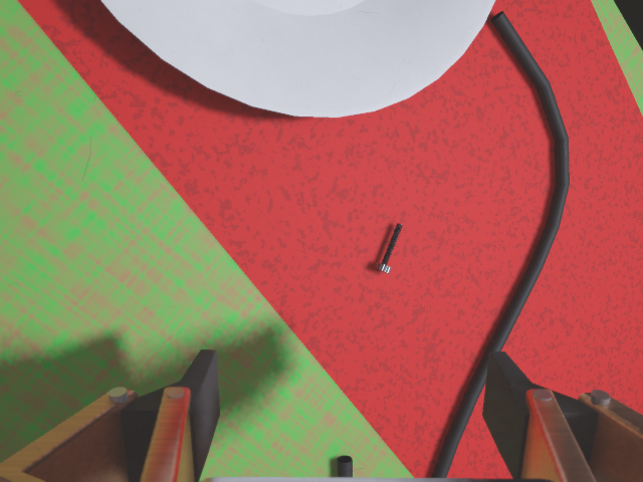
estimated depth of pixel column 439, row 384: 257 mm.
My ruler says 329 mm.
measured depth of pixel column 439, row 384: 329 mm.
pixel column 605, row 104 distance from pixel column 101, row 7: 318 mm.
